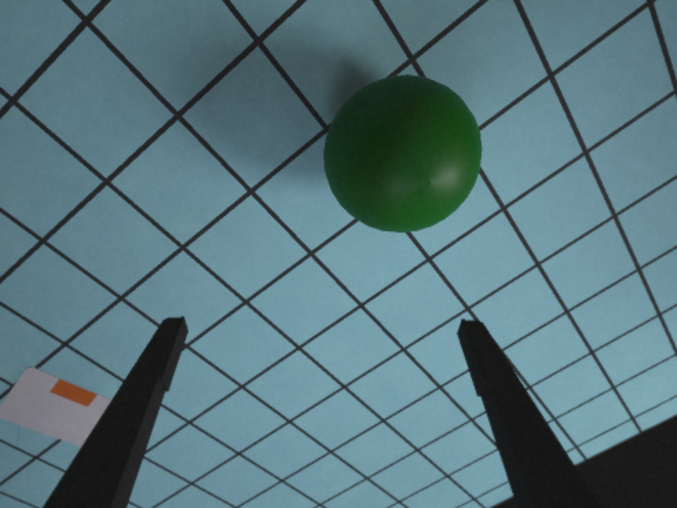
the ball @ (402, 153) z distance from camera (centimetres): 15
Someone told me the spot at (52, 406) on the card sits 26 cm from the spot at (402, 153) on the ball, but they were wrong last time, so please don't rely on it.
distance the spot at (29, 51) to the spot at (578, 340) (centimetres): 37
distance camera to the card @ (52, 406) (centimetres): 26
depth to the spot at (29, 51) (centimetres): 16
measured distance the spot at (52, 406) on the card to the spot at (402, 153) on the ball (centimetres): 28
